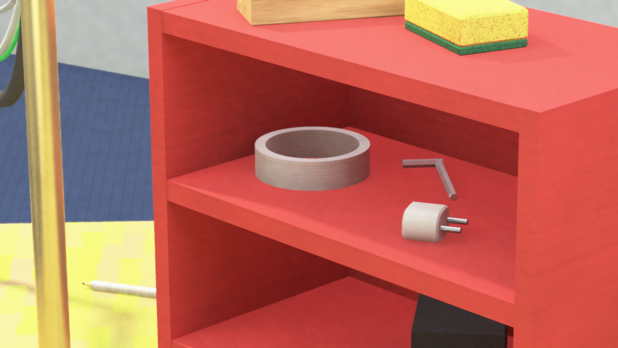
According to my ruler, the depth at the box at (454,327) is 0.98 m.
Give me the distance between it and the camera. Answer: Measured from the camera, the box at (454,327) is 0.98 m away.
